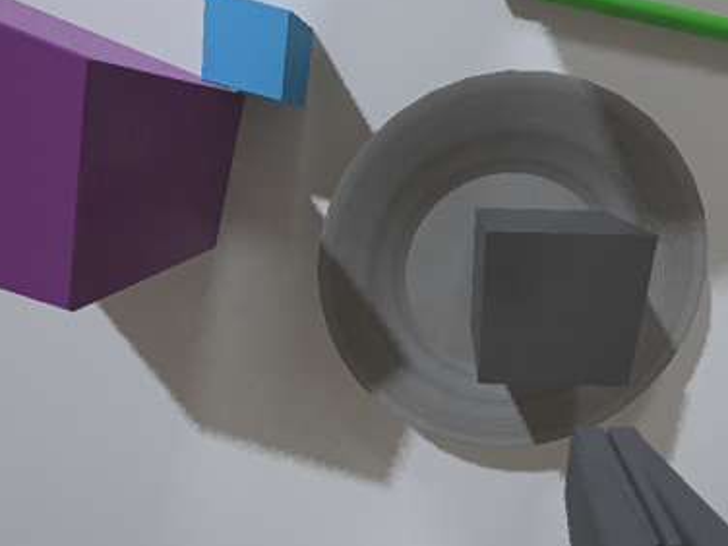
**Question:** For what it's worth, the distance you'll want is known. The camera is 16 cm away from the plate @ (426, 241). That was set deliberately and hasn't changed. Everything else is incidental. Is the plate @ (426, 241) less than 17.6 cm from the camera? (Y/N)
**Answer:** Y

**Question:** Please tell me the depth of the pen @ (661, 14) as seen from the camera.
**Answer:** 12.7 cm

